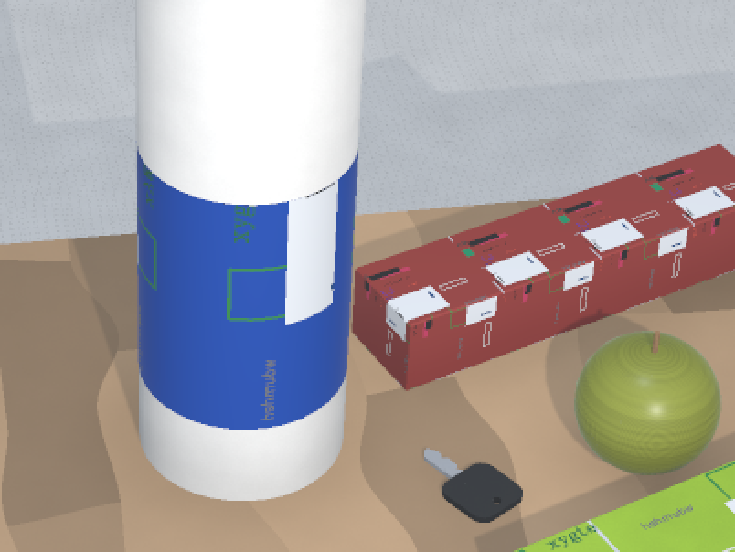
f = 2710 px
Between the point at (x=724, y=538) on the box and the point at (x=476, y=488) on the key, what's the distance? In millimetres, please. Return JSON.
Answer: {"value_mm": 115}
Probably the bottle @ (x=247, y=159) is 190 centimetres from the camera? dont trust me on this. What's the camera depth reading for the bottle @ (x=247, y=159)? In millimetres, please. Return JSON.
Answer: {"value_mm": 1024}
